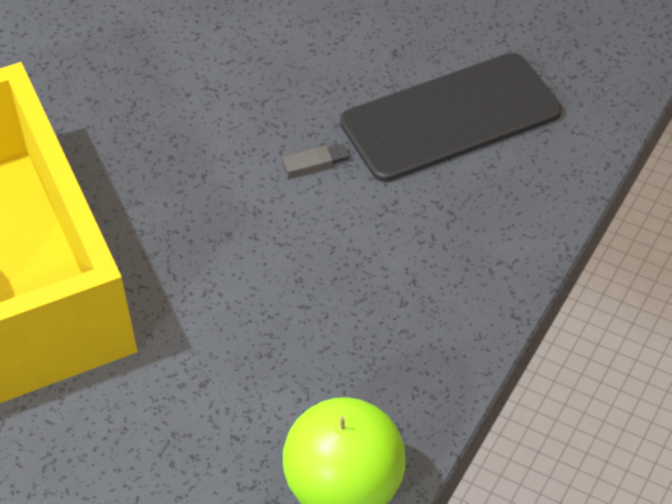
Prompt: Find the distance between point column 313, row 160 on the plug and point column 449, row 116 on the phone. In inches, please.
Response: 4

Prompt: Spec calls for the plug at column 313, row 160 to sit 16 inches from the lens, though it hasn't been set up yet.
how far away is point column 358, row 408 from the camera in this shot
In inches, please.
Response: 33.7

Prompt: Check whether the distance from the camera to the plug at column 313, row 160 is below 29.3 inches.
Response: no

